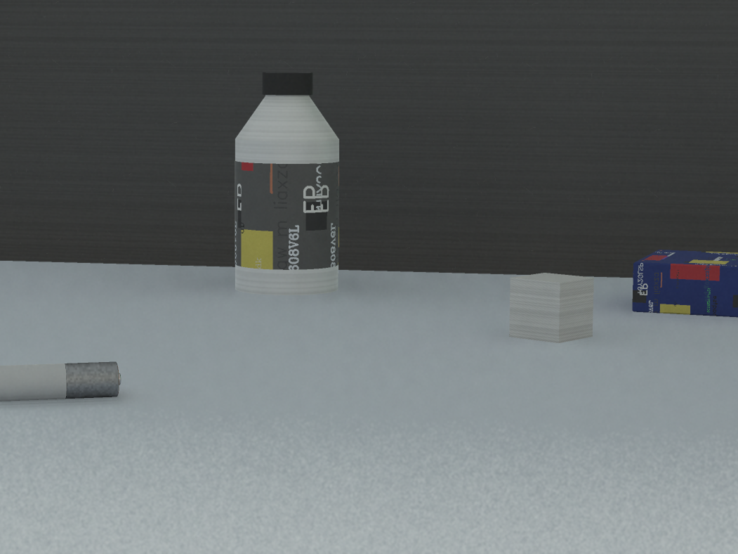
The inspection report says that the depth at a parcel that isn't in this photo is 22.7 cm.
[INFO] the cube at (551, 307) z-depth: 91.1 cm.
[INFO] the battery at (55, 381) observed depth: 74.2 cm.
